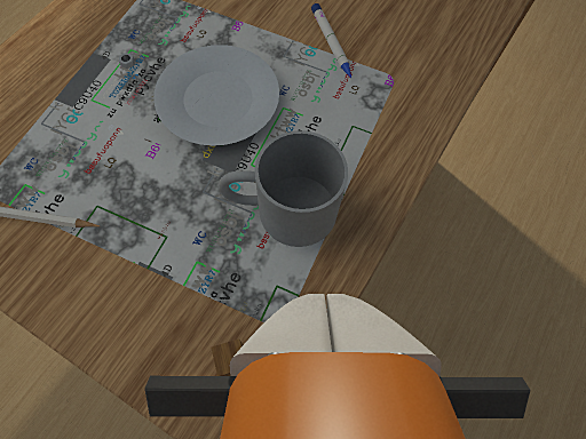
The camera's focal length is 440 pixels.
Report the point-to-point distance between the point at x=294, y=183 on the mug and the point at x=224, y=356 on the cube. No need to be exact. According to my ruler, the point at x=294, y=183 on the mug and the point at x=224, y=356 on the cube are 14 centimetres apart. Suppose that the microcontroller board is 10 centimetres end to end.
14 centimetres.
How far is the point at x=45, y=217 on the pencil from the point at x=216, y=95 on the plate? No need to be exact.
17 centimetres.
